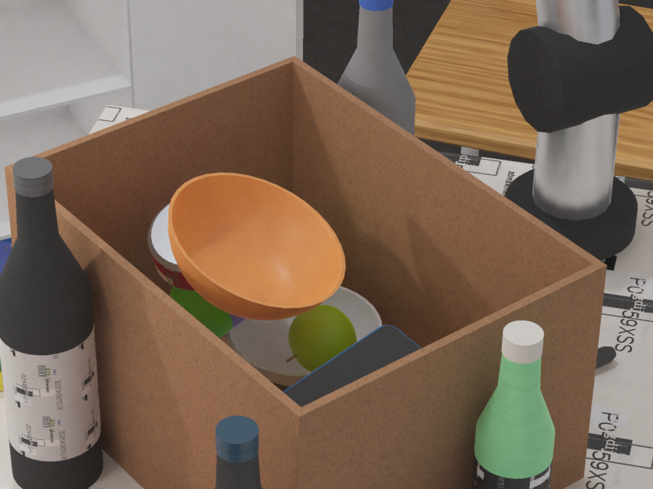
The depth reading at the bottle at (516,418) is 1.56 metres.
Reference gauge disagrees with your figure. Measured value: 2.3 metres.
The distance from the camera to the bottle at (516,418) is 2.3 metres.
